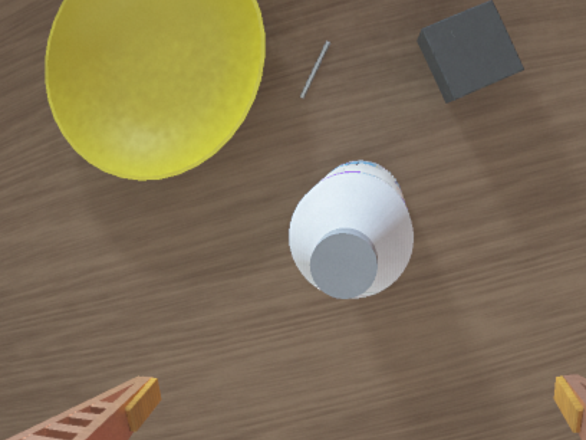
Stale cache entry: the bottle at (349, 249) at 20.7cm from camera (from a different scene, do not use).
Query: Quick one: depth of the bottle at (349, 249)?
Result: 23.8cm.
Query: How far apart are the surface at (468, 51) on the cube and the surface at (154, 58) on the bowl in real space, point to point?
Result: 25.6cm.
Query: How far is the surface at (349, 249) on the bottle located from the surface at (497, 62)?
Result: 20.3cm.
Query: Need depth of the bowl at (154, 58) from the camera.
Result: 44.1cm.
